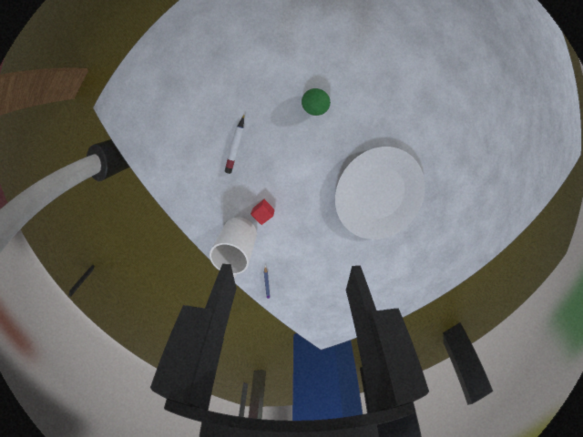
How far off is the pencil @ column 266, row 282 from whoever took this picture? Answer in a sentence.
It's roughly 45.3 cm from the lens.

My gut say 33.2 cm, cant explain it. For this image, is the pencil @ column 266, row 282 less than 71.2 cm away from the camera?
Yes.

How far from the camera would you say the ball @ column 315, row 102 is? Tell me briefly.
24.9 cm from the camera.

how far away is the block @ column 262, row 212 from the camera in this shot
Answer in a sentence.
The camera is 34.6 cm from the block @ column 262, row 212.

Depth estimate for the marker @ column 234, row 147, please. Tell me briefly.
Close to 30.8 cm.

